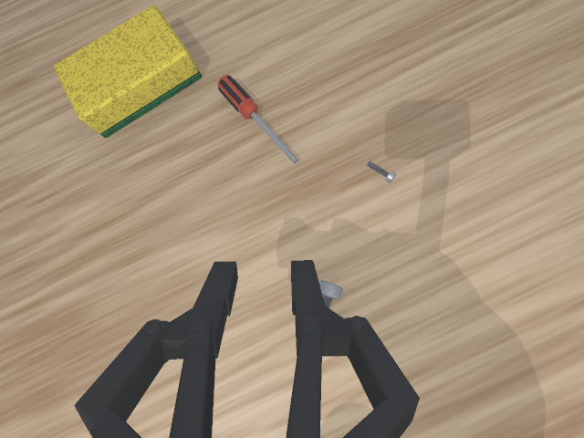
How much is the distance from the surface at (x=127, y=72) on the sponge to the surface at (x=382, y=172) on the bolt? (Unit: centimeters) Roughly 20.6 centimeters.
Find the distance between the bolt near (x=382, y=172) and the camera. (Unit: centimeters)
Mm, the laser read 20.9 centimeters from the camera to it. 20.9 centimeters.
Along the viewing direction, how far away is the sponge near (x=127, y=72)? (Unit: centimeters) Roughly 22.9 centimeters.
